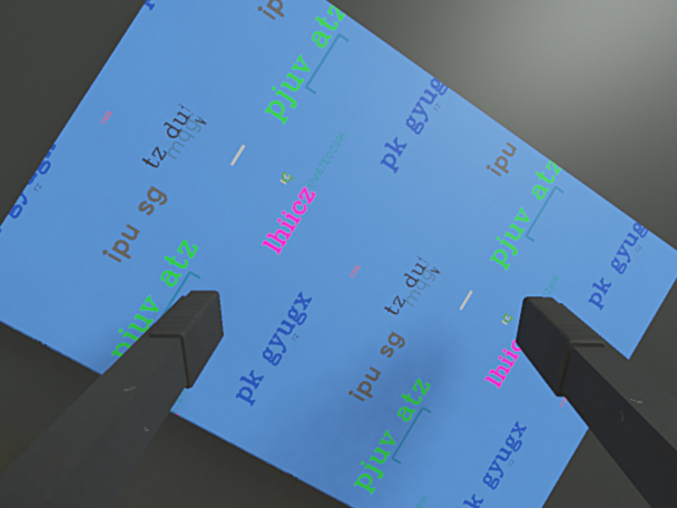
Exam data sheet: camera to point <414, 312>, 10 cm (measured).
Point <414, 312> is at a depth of 10 cm.
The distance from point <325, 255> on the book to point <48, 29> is 9.6 cm.
